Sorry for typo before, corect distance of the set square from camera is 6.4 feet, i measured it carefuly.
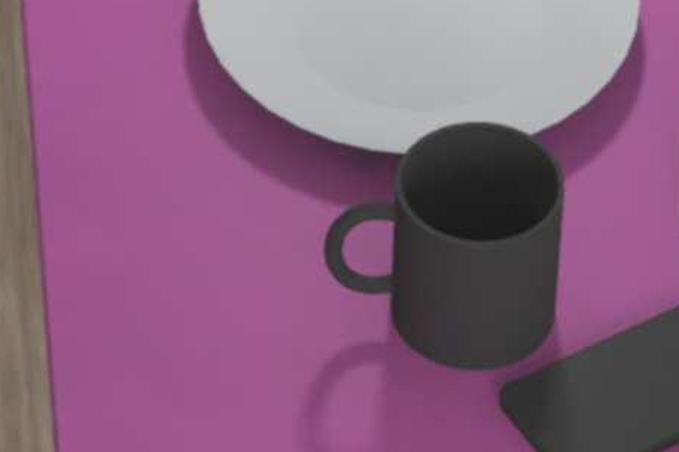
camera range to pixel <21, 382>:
12.5 feet.
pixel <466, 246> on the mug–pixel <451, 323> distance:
0.2 feet.
